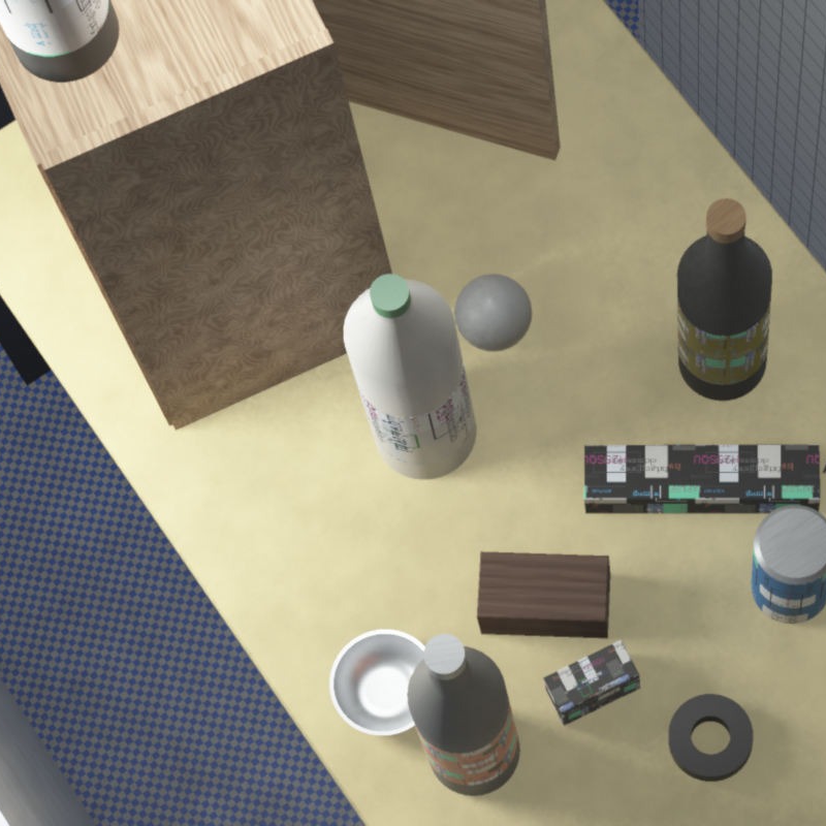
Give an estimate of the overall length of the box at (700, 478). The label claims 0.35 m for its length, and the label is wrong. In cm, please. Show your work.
Distance from the camera ≈ 236.1 cm
Endpoints: (584, 479), (819, 479)
Size in pixels = 819 - 584 = 235 px
Focal length ≈ 2840 px
Actual size = distance from the camera · size in pixels / focal length = 236.1 · 235 / 2840 = 19.5 cm
